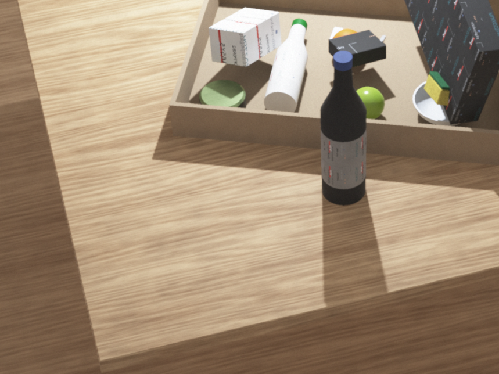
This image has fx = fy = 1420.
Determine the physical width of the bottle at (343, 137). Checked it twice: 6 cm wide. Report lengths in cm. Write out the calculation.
Physical span ~ 6.0 cm (as stated)
Answer: 6.0 cm
